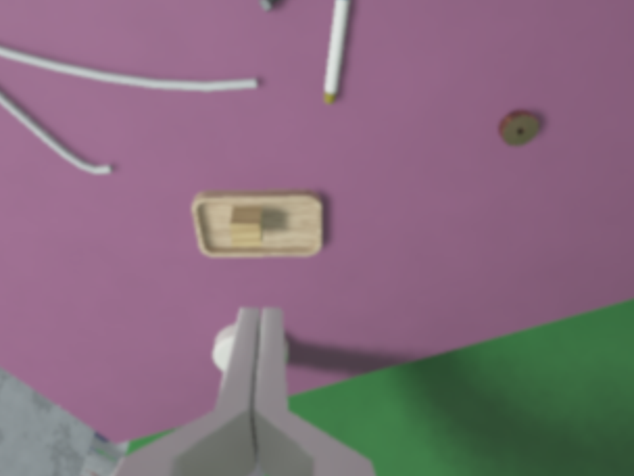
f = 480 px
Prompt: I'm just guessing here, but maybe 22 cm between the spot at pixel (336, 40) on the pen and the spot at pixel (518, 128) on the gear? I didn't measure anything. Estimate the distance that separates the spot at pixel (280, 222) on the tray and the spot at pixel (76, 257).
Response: roughly 22.5 cm

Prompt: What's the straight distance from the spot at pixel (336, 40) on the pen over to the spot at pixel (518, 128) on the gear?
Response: roughly 17.2 cm

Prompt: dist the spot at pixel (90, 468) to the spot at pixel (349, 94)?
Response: roughly 236.8 cm

